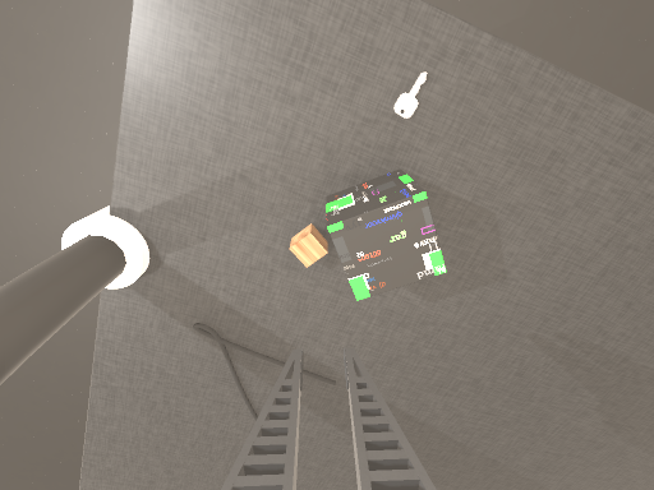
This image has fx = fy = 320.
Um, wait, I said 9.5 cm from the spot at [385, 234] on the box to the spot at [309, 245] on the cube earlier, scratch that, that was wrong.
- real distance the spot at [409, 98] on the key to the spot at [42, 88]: 111.2 cm
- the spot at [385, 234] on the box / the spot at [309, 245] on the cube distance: 10.3 cm
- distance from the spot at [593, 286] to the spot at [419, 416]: 31.1 cm
